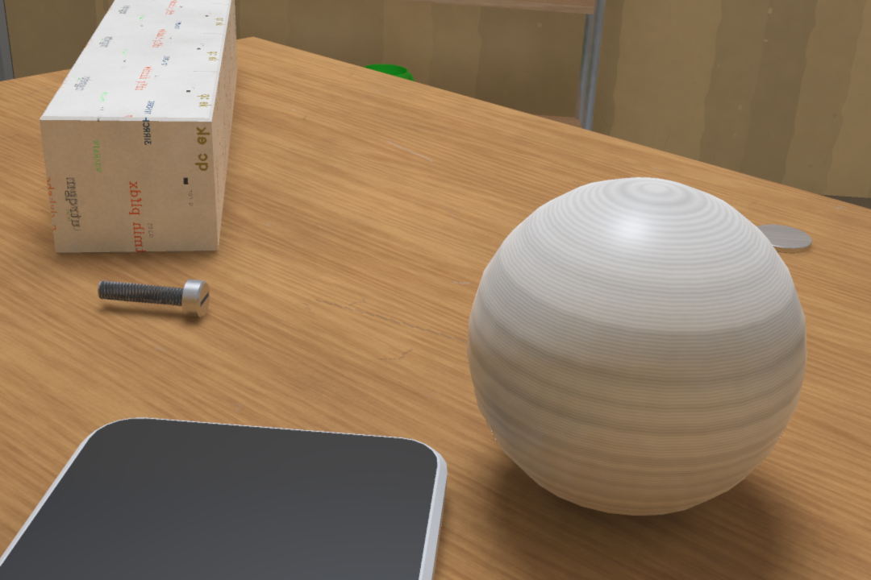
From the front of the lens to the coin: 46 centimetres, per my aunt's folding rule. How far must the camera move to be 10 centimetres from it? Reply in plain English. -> It works out to 36 centimetres.
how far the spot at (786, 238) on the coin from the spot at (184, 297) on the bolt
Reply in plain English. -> It comes to 25 centimetres.
